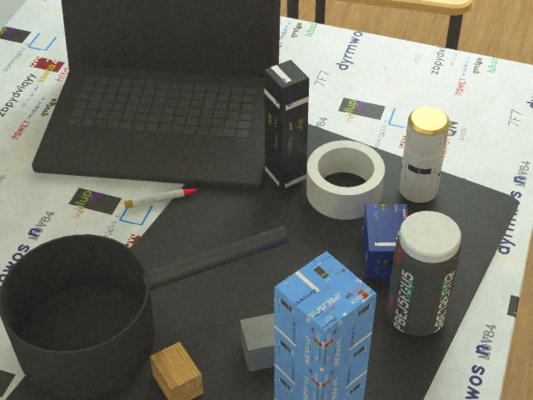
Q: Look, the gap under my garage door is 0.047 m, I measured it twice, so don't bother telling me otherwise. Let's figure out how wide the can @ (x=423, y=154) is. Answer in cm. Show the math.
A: Depth ≈ 124.6 cm
Opposite edges: (404, 151), (443, 158)
Size in the image = √((443 − 404)² + (158 − 151)²) = 40 px
Focal length ≈ 960 px
Physical size = depth × size in the image / focal length = 124.6 × 40 / 960 = 5.2 cm
